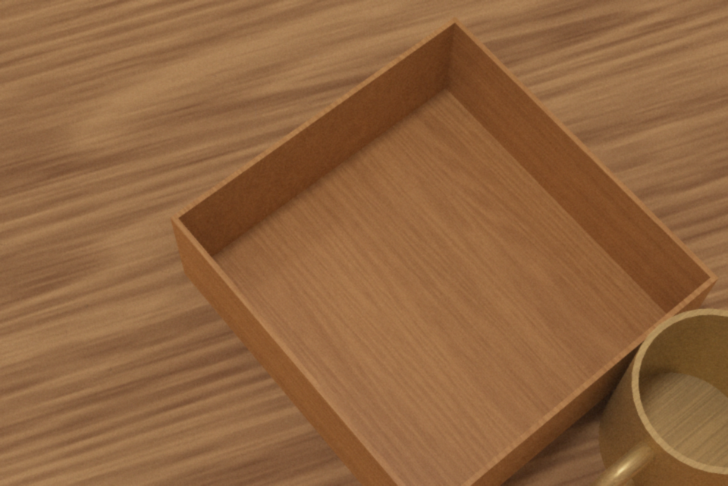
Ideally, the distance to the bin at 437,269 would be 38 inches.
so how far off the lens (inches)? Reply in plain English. The bin at 437,269 has a depth from the camera of 28 inches.
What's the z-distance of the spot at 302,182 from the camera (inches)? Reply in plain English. Relative to the camera, the spot at 302,182 sits at a depth of 29 inches.
